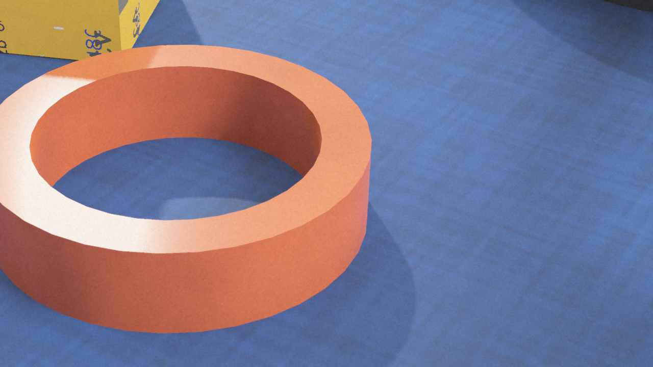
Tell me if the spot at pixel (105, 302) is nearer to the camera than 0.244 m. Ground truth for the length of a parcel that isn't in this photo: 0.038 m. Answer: No.
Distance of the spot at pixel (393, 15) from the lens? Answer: 0.458 m.
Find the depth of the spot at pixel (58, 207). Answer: 0.314 m.
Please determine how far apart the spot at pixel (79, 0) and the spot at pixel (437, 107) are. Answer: 0.117 m.
